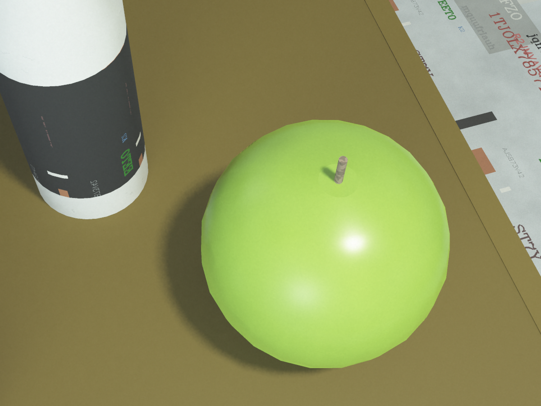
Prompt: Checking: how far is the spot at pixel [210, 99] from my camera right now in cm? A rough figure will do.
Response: 32

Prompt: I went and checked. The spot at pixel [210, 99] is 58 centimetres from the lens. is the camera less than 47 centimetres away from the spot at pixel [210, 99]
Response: No

